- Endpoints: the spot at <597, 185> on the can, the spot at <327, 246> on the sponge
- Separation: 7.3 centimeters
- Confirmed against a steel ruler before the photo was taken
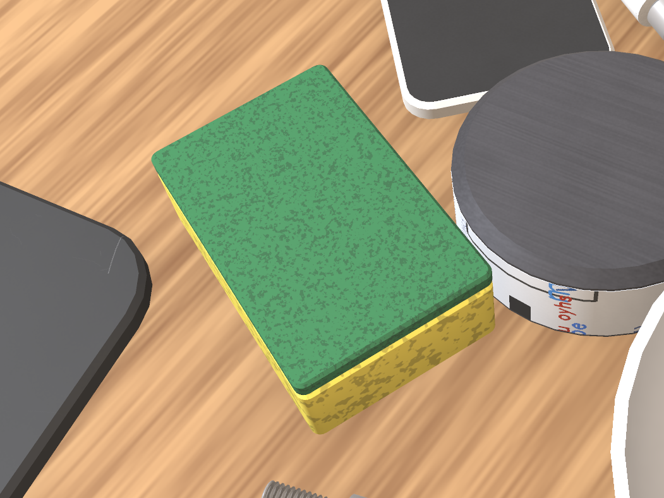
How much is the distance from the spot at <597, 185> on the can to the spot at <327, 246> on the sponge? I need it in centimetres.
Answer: 7.3 centimeters
